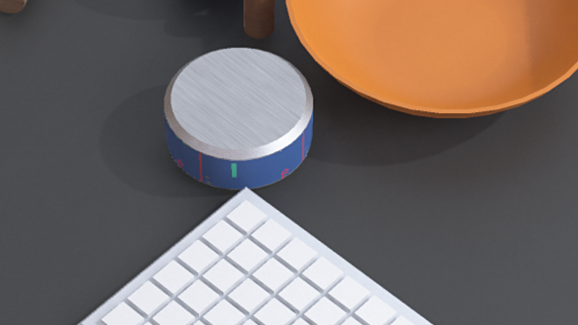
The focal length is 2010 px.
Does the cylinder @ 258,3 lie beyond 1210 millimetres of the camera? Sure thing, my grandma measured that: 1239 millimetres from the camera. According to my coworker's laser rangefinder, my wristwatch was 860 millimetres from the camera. Yes
